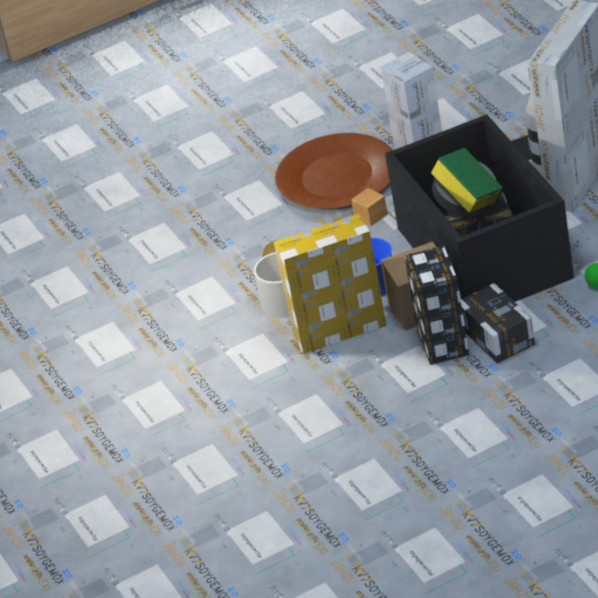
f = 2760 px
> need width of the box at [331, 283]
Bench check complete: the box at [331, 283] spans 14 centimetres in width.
14 centimetres
